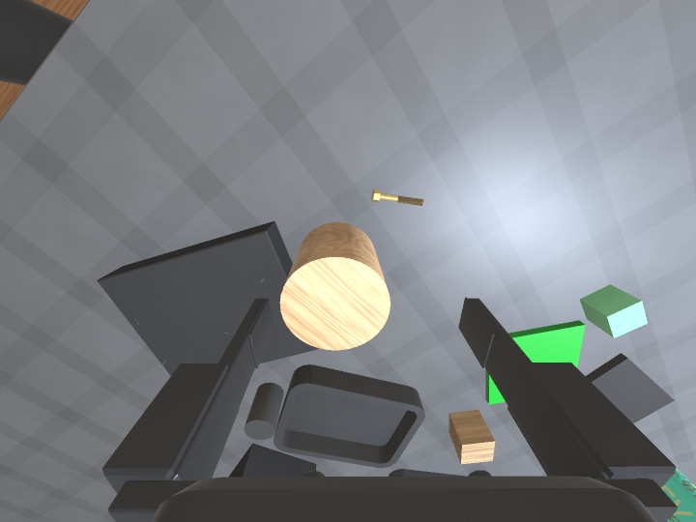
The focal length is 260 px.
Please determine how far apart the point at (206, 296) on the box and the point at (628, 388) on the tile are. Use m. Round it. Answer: They're about 0.33 meters apart.
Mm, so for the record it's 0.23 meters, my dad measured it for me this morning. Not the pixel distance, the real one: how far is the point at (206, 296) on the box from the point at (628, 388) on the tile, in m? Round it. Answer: 0.23 meters, as you mentioned.
